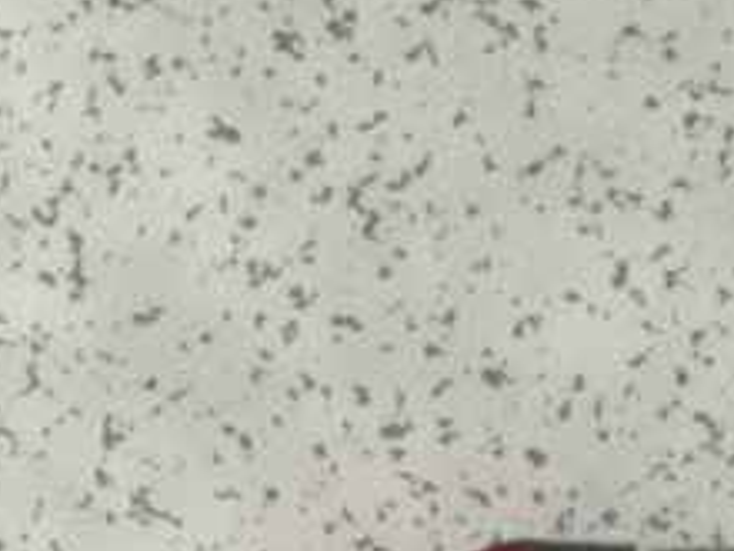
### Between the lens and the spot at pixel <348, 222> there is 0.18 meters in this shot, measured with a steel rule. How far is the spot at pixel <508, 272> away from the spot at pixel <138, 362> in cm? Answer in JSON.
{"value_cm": 8.1}

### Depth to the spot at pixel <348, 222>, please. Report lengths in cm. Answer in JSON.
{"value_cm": 18}

